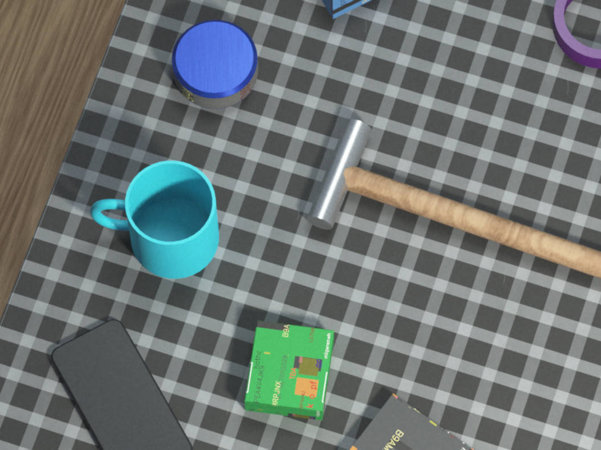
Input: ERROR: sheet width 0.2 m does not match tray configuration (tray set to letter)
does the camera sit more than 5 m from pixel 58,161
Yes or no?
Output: No
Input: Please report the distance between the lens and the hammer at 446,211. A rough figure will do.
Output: About 3.2 m
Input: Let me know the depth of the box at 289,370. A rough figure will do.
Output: About 3.1 m
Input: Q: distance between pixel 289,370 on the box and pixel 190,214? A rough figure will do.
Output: About 0.2 m
